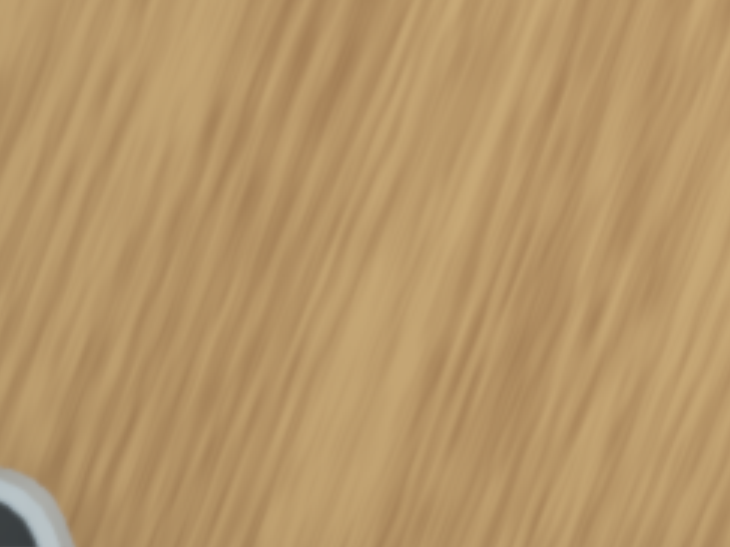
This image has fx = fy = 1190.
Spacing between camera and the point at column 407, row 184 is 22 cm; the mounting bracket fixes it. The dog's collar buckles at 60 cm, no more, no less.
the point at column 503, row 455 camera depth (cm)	22.4
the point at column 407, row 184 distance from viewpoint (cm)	22
